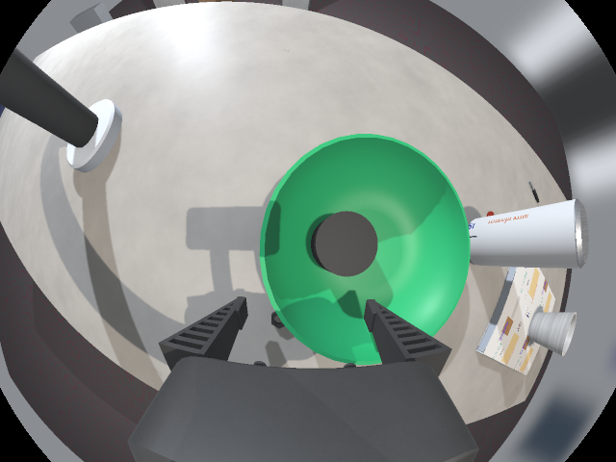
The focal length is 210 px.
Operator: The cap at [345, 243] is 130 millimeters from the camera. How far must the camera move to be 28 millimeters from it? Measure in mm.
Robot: It works out to 102 millimeters.
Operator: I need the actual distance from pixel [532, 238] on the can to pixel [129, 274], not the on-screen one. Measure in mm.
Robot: Straight line: 315 millimeters.
